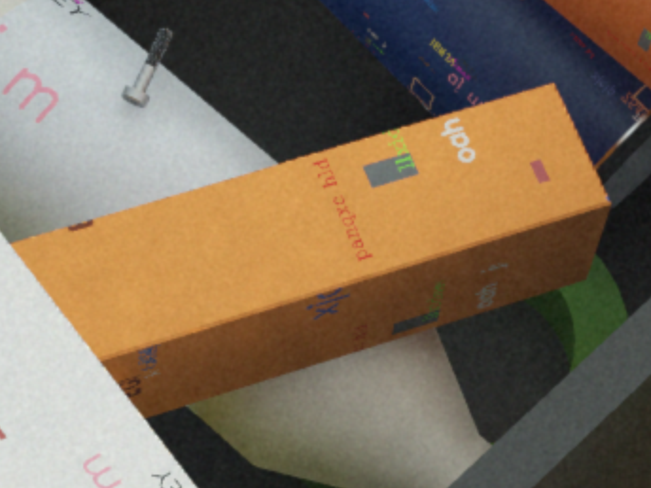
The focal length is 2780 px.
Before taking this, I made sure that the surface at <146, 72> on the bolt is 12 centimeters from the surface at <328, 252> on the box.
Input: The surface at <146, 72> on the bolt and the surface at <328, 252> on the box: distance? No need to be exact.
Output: 12 centimeters.
